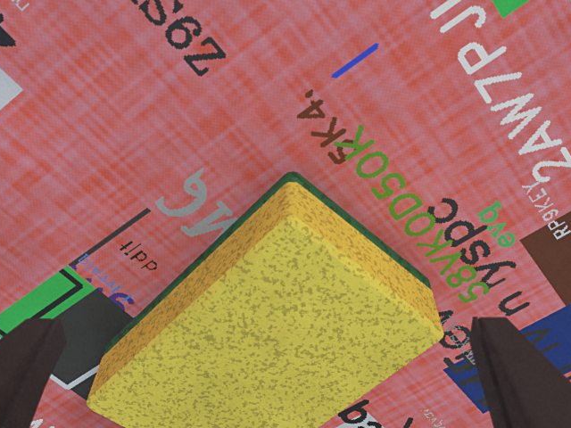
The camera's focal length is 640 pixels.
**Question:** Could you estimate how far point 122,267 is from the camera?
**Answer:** 238 mm.

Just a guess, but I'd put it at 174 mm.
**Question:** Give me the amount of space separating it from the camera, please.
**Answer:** 238 mm.

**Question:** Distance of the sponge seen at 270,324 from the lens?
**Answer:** 210 mm.

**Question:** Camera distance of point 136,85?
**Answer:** 199 mm.

